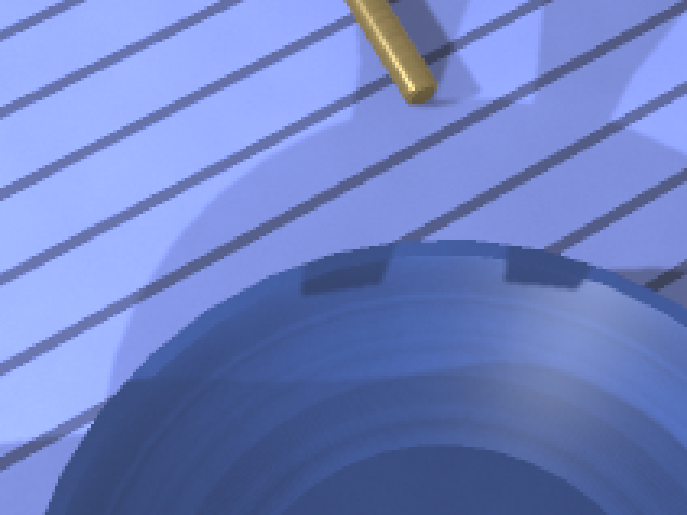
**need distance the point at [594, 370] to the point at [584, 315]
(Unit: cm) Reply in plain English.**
I get 1 cm.

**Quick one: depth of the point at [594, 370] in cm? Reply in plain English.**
Close to 23.7 cm.

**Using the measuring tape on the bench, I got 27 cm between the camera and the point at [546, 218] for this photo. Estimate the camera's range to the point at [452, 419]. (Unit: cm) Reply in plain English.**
Depth: 24.4 cm.

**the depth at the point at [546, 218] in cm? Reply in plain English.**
The camera is 27 cm from the point at [546, 218].

